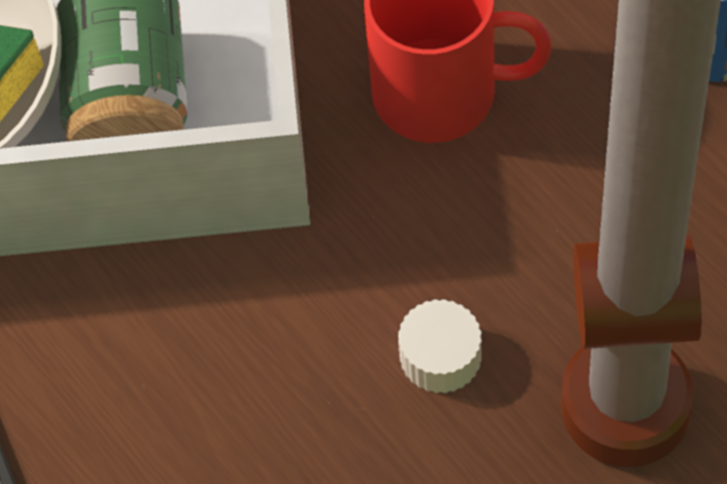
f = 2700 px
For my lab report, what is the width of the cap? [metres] About 0.05 m.
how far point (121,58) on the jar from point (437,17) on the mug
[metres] About 0.22 m.
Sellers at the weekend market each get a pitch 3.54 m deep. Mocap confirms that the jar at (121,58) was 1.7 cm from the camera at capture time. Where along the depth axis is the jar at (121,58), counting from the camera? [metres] Roughly 1.74 m. The 1.7 cm figure must have the wrong number or unit.
